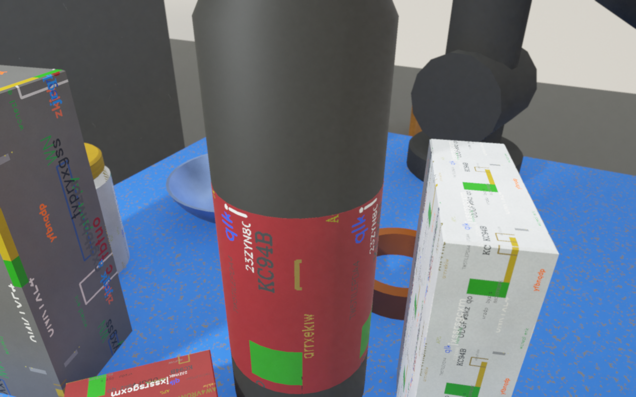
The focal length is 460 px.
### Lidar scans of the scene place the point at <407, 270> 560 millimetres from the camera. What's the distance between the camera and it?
560 millimetres

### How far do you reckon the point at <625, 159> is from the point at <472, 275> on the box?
Around 4287 millimetres

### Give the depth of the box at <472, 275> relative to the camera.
Around 212 millimetres

